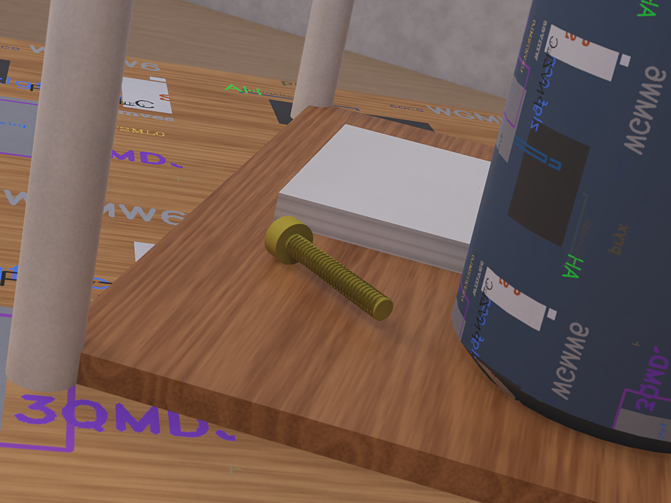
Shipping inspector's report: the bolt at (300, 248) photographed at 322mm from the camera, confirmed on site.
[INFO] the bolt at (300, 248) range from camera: 322mm
